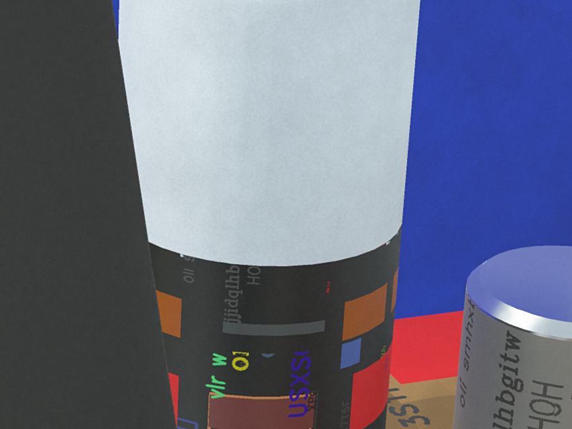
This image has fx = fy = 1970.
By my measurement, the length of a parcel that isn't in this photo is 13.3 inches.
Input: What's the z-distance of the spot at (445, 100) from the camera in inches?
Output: 44 inches
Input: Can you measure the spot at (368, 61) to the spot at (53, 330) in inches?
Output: 10.5 inches
